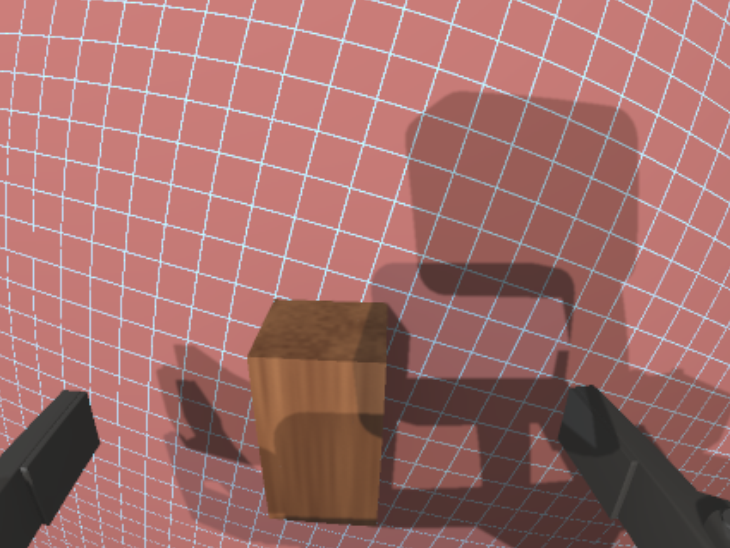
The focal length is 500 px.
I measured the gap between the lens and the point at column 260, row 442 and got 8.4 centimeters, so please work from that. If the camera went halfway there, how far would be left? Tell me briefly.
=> That comes to 4.2 centimeters.
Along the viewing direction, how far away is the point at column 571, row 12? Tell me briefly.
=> 7.3 centimeters.
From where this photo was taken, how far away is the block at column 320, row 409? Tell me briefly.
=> That's 8 centimeters.
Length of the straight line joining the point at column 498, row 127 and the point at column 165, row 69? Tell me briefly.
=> 6 centimeters
